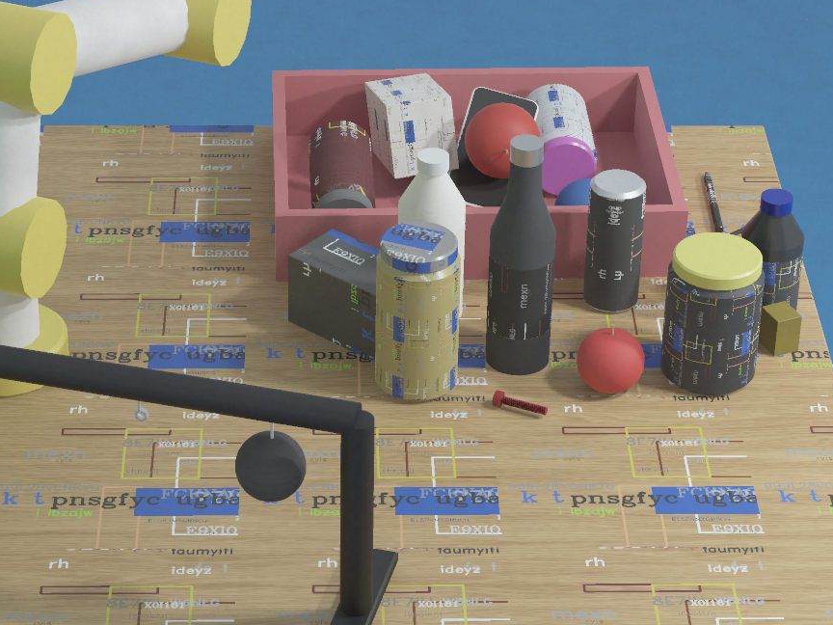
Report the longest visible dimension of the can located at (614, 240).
About 0.14 m.
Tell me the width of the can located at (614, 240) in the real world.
About 0.05 m.
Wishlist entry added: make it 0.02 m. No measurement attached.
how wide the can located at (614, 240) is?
About 0.05 m.
